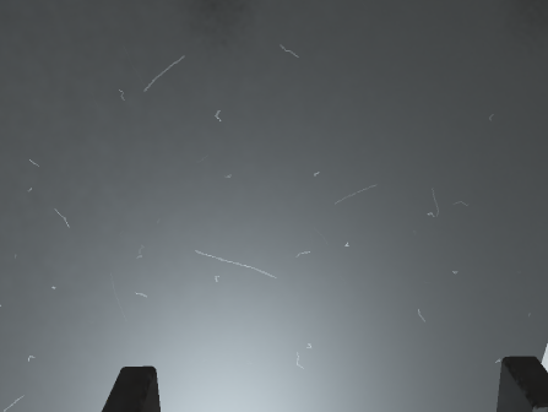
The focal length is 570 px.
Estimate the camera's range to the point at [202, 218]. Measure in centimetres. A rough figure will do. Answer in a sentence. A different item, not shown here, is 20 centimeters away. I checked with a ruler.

The z-distance from the camera to the point at [202, 218] is 19 centimeters.

